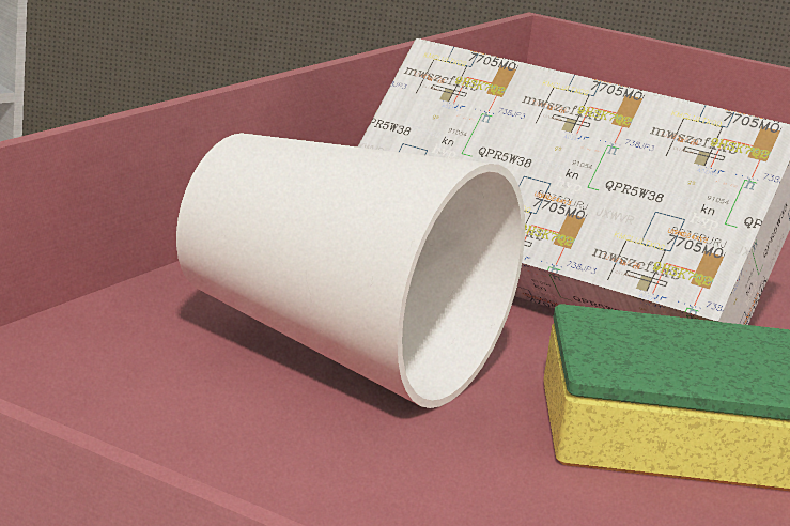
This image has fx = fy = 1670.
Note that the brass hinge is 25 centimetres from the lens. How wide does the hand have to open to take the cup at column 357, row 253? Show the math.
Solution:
Depth ≈ 60.1 cm
Endpoints: (335, 361), (361, 147)
Apparent span = √((361 - 335)² + (361 - 147)²) = 216 px
Physical span = depth · apparent span / focal length = 60.1 · 216 / 1670 = 7.8 cm
